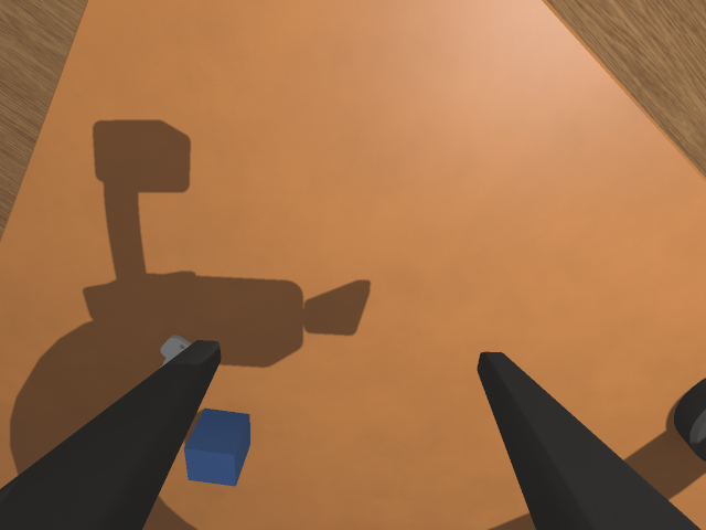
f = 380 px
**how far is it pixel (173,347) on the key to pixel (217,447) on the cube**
That's roughly 83 mm.

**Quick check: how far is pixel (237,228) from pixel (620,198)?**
It comes to 229 mm.

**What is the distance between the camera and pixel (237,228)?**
245 mm from the camera.

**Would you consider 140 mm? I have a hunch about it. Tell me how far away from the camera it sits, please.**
Estimated at 245 mm.

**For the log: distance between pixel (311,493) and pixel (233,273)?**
About 240 mm.

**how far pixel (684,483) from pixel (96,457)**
I get 438 mm.

